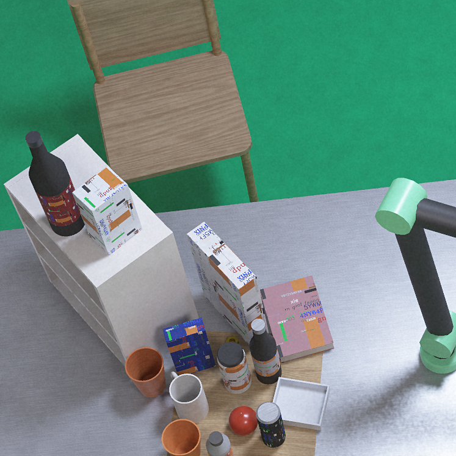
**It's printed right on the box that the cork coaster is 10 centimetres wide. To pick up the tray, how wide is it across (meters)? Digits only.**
0.12

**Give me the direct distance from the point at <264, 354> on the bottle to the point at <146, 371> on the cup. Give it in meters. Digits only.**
0.32

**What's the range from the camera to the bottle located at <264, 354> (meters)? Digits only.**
2.92

